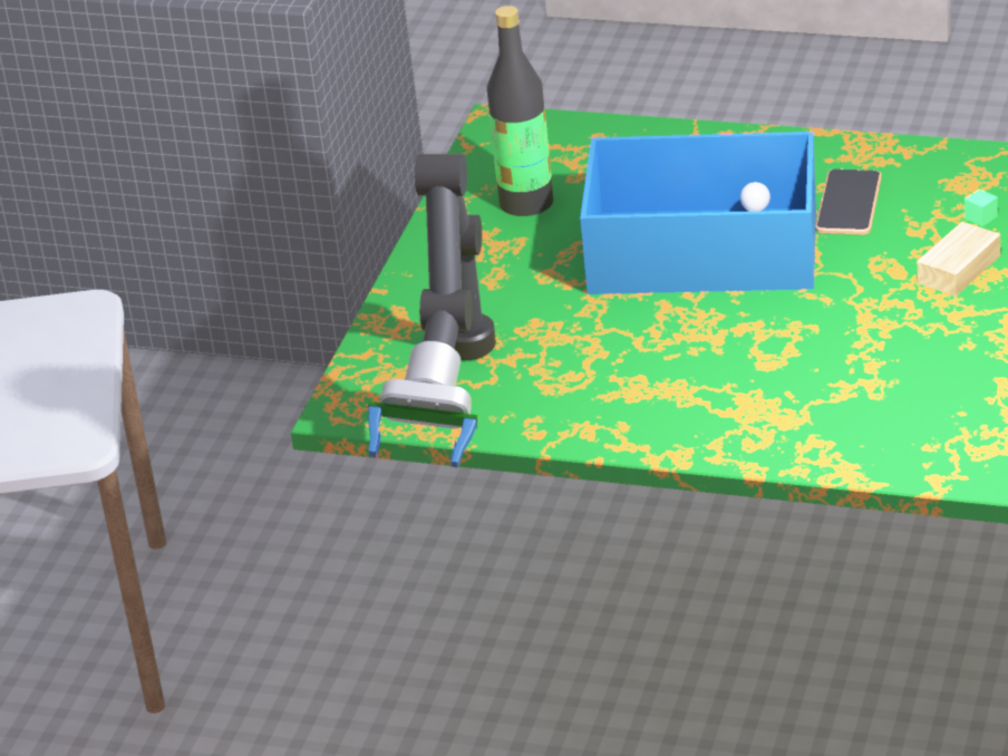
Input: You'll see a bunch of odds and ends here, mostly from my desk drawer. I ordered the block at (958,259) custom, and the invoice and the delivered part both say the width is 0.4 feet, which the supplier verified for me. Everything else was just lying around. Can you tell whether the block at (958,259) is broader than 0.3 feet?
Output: yes
